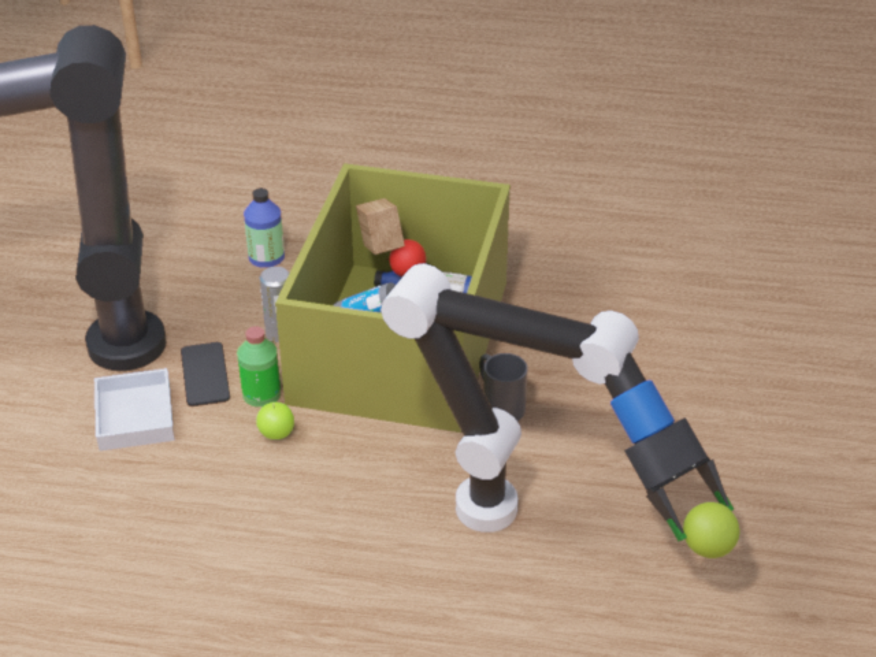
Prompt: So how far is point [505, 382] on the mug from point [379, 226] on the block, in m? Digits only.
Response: 0.38

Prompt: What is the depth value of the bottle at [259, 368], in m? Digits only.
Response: 2.26

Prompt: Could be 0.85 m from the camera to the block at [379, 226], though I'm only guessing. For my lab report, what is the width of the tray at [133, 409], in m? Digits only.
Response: 0.12

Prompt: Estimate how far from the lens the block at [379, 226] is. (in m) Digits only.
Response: 2.4

